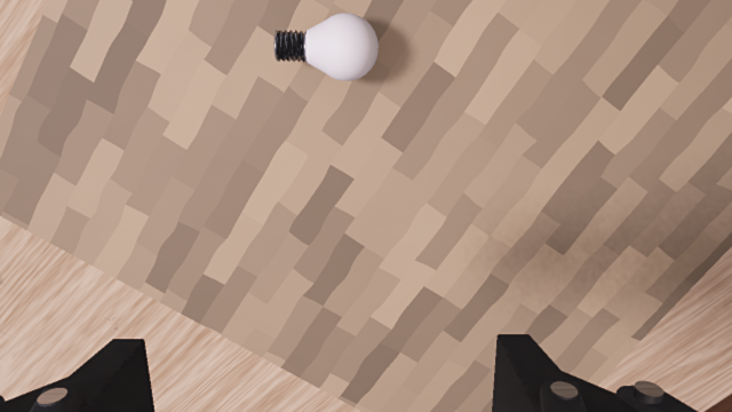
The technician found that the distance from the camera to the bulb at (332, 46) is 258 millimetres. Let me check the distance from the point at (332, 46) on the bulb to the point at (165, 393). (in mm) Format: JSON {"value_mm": 284}
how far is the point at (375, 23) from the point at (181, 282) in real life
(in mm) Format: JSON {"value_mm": 214}
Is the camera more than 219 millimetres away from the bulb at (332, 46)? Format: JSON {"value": true}
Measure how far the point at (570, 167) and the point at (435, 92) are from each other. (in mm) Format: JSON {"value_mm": 100}
